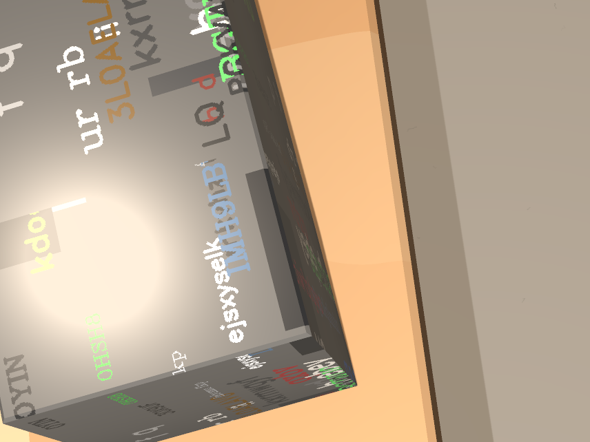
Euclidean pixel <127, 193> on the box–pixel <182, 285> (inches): 0.9
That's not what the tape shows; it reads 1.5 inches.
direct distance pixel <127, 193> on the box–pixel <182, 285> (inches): 1.5
